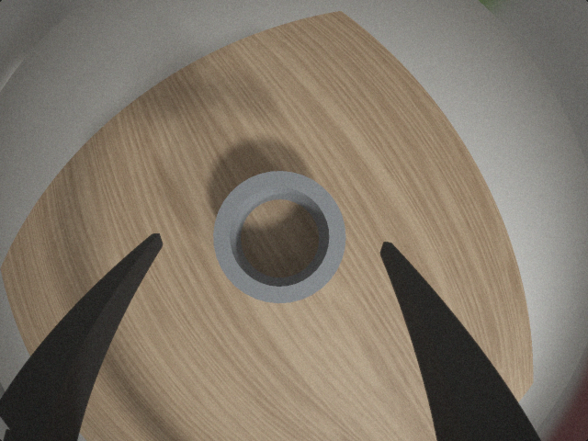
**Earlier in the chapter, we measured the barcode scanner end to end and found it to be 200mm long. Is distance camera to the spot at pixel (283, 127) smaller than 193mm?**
Nope.

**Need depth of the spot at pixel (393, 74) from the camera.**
251mm.

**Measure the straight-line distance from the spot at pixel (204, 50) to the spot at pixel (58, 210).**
1280mm.

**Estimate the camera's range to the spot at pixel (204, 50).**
1006mm.

